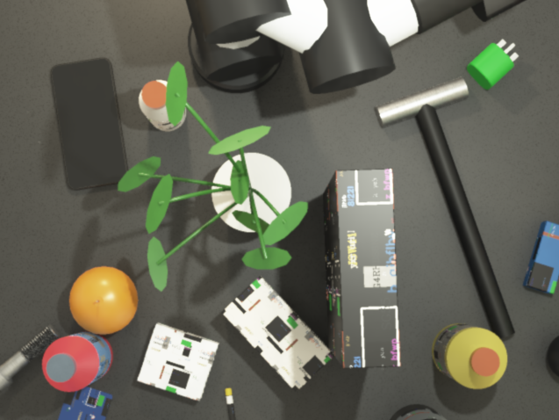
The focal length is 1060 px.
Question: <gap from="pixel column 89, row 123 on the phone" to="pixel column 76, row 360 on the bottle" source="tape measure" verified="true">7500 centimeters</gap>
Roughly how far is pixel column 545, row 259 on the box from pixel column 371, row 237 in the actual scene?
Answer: Around 35 centimeters.

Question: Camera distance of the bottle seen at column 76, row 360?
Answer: About 114 centimeters from the camera.

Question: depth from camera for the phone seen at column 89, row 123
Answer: I'd say 129 centimeters.

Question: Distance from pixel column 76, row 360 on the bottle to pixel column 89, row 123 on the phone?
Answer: About 31 centimeters, going by the photo. Is 7500 centimeters a typo?

